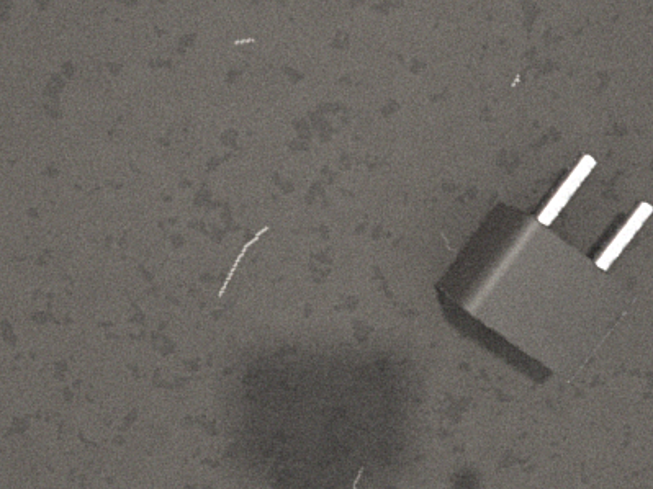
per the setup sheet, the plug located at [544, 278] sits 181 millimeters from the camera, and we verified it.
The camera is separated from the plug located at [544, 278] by 181 millimeters.
